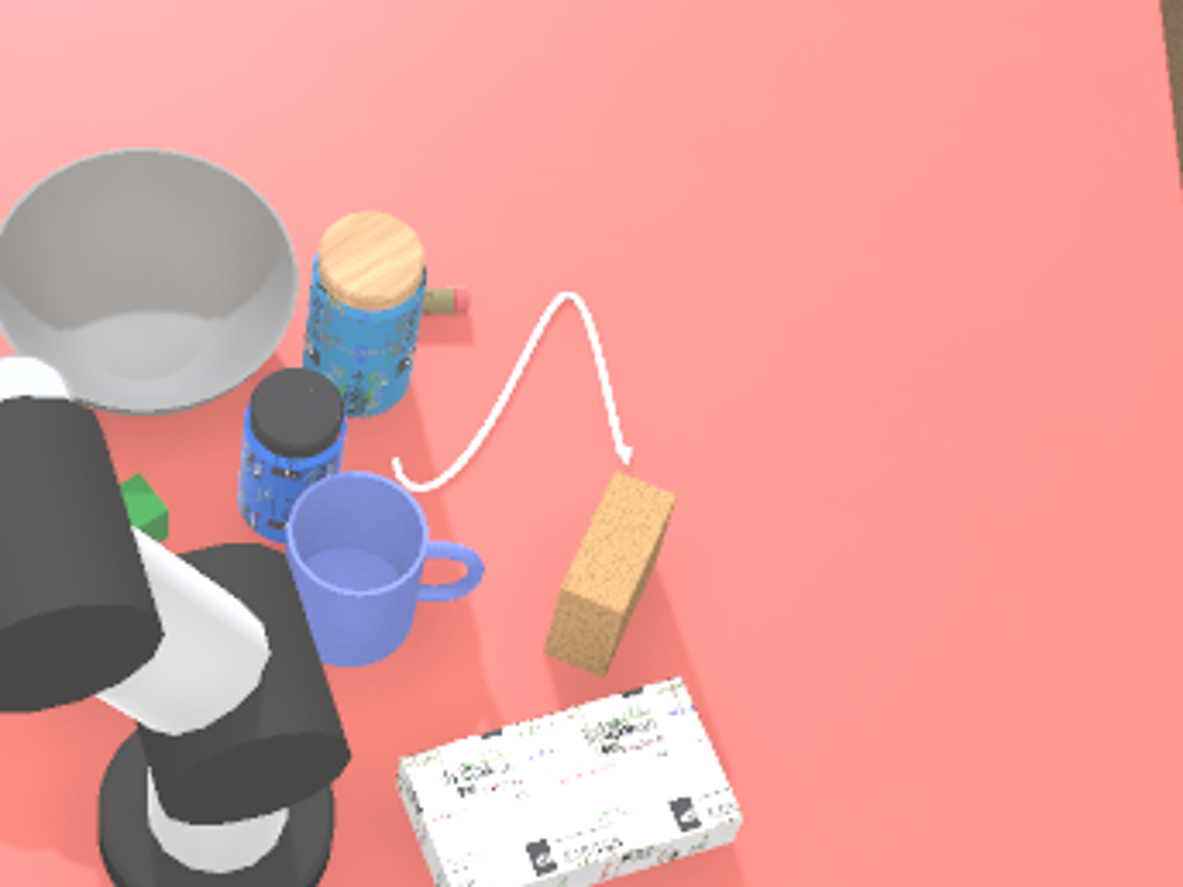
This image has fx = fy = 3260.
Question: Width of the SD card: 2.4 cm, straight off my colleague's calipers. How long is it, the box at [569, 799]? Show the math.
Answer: Depth ≈ 186.6 cm
Edges: (422, 844), (715, 755)
Size in pixels = sqrt((715 - 422)^2 + (844 - 755)^2) = 306 px
Actual size = depth * size in pixels / focal length = 186.6 * 306 / 3260 = 17.5 cm
